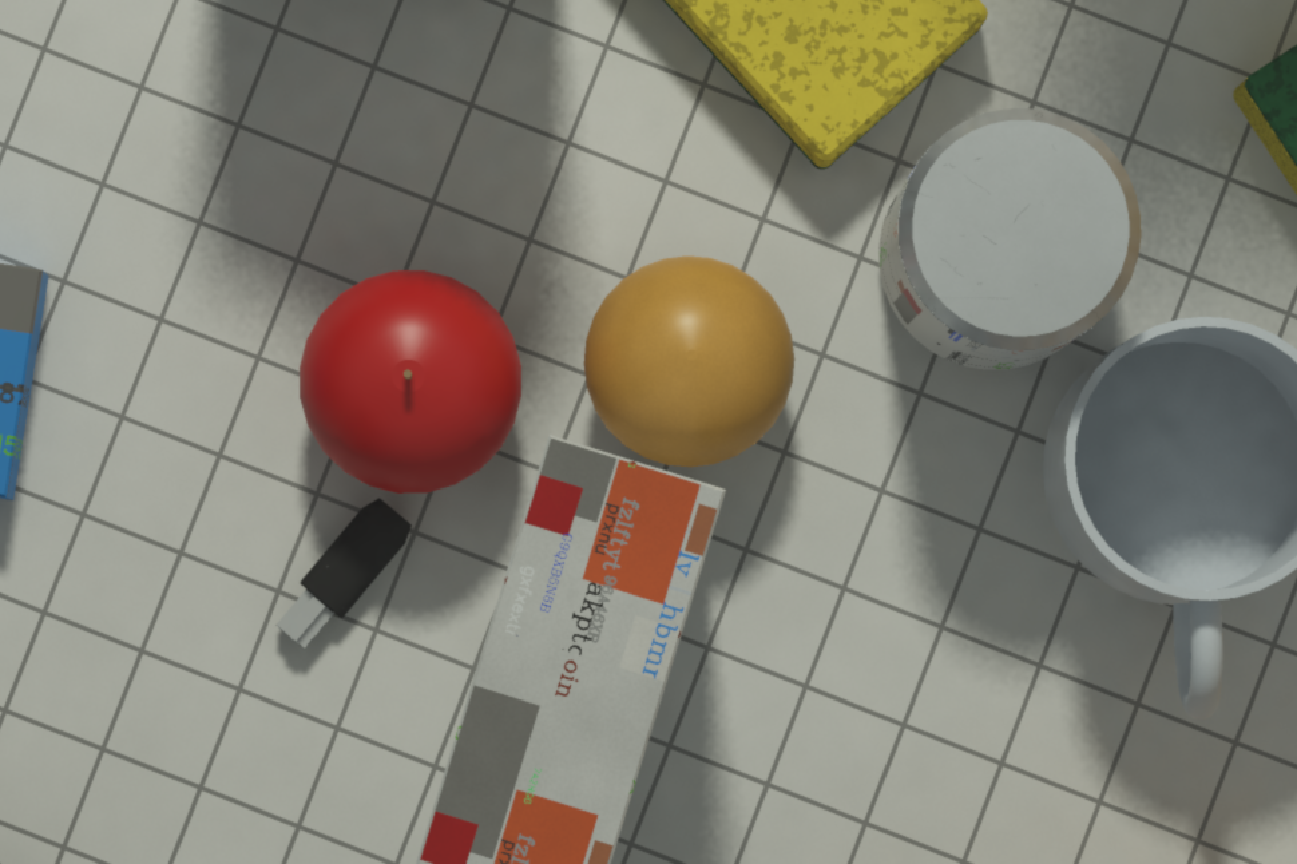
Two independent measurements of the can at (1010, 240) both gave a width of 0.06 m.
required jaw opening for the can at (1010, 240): 0.06 m
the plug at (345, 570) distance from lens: 1.54 m
